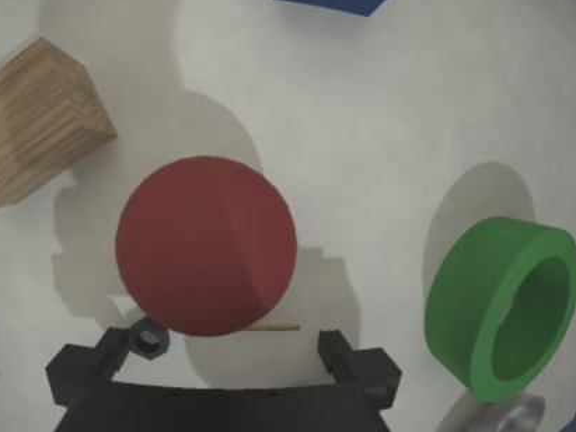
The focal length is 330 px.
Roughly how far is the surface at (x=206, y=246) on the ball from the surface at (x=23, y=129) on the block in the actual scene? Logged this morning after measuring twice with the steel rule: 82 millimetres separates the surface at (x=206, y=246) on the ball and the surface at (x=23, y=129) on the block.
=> 82 millimetres
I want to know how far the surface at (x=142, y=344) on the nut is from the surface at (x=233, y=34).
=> 162 millimetres
